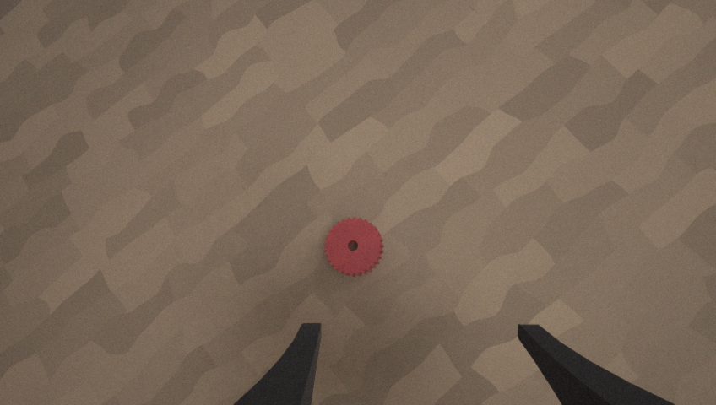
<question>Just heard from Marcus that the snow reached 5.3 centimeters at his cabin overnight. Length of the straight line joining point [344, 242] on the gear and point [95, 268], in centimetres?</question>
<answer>Roughly 20 centimeters.</answer>
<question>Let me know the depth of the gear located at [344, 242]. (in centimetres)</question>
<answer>Roughly 29.2 centimeters.</answer>
